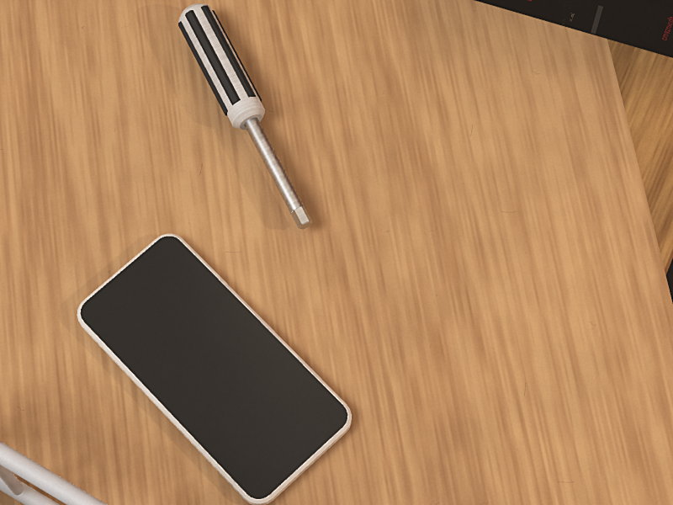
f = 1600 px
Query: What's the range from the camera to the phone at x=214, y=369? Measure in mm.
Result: approx. 842 millimetres
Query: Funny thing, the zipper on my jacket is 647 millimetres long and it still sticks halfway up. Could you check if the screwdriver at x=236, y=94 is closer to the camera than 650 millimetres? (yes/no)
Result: no
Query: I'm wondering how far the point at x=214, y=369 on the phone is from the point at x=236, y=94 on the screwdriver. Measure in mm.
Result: approx. 156 millimetres
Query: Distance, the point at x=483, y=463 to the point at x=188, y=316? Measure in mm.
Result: approx. 174 millimetres
